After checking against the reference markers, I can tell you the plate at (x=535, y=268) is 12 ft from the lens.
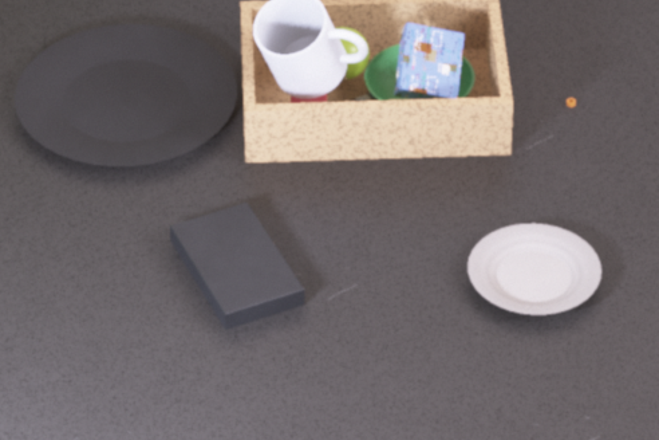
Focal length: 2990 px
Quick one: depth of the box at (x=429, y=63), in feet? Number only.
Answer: 12.6
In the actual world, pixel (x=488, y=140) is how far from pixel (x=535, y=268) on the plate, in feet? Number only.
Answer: 0.7
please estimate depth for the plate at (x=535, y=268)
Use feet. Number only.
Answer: 12
